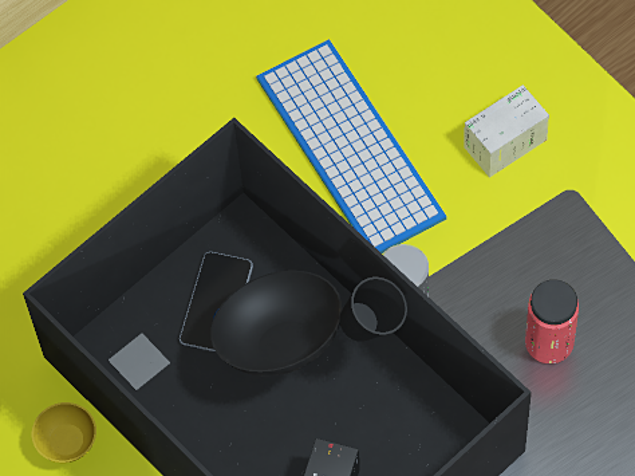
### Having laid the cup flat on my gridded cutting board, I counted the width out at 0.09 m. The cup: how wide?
0.09 m

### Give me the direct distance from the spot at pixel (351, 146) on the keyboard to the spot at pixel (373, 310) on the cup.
approx. 0.33 m

